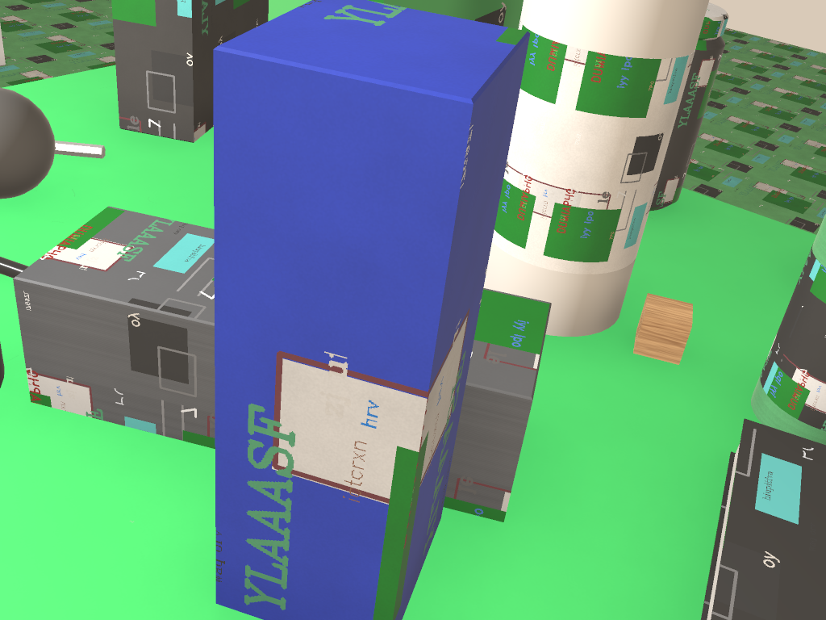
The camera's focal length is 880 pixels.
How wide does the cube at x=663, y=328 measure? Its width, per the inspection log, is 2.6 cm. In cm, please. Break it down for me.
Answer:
True size ≈ 2.6 cm (given)
Answer: 2.6 cm
